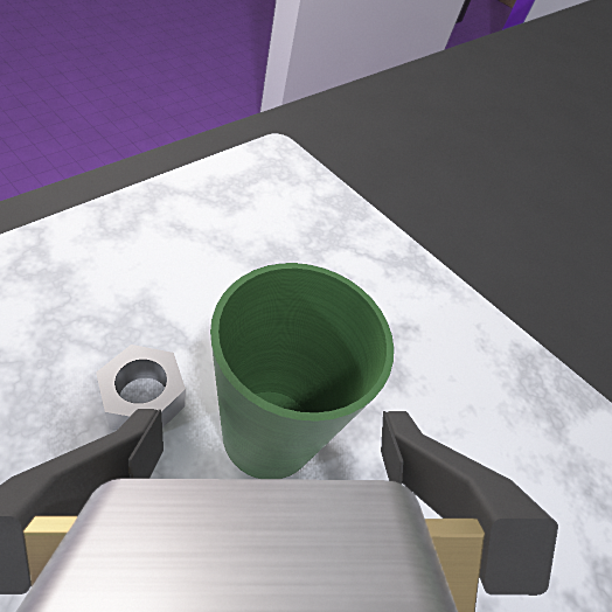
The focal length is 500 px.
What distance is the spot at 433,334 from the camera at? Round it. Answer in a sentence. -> The z-distance from the camera to the spot at 433,334 is 33 cm.
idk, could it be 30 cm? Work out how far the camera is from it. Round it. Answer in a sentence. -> The distance between the lens and the spot at 433,334 is 33 cm.
